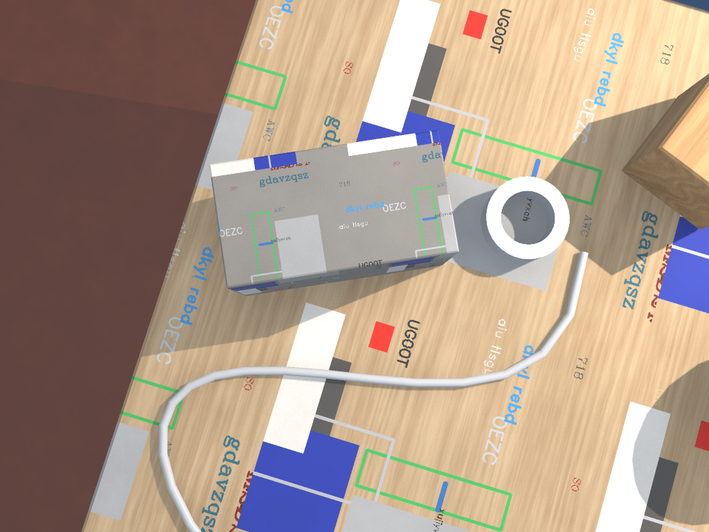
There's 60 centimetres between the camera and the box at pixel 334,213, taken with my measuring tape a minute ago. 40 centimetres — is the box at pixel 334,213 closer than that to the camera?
No
